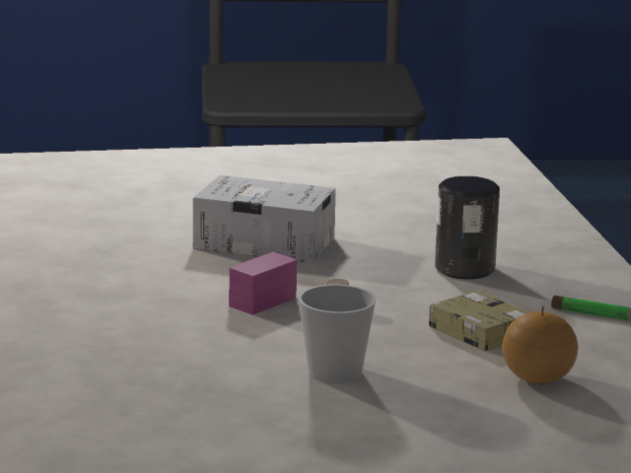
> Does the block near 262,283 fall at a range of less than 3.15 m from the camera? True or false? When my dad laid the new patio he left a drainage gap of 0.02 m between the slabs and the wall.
True
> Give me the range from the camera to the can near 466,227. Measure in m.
~2.14 m
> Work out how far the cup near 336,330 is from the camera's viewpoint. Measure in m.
~1.85 m
